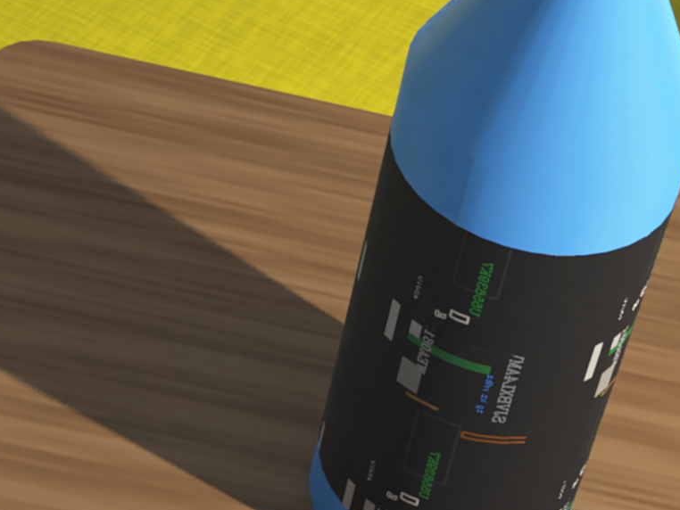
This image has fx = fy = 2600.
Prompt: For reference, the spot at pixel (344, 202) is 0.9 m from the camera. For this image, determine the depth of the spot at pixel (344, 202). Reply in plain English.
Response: That's 0.9 m.

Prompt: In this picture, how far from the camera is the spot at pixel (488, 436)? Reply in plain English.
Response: That's 0.73 m.

